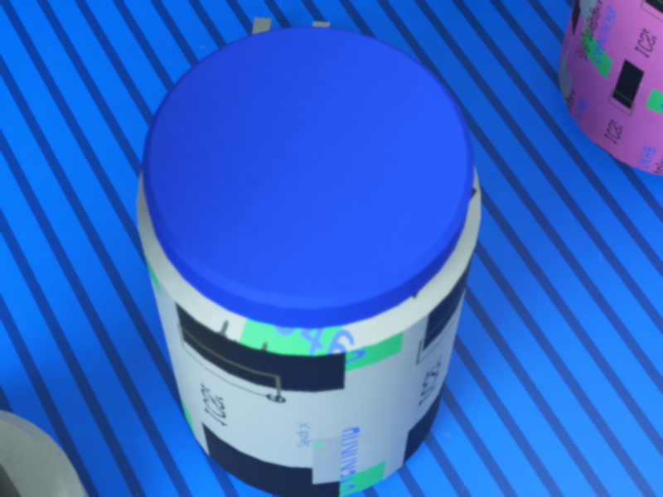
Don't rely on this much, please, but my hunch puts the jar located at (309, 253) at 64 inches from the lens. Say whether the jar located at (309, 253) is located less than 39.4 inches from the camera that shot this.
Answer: Yes.
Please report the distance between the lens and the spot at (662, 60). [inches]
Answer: 16.2
